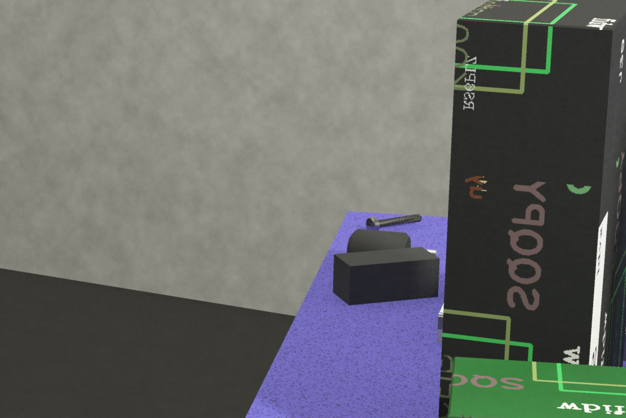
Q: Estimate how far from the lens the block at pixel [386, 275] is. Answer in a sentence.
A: It's 99.8 centimetres away.
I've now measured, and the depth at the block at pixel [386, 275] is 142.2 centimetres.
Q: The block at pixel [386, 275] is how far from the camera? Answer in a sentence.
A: That's 142.2 centimetres.
